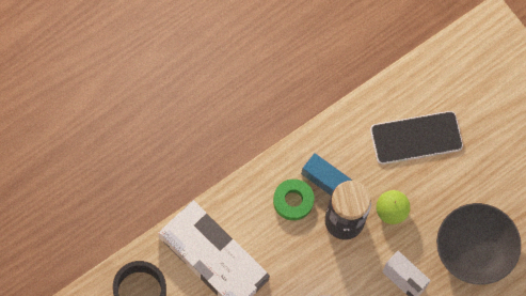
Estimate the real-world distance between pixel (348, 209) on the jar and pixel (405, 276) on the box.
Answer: 0.16 metres.
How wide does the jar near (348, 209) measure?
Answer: 0.07 metres.
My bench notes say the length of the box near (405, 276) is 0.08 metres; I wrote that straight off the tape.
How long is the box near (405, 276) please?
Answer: 0.08 metres.
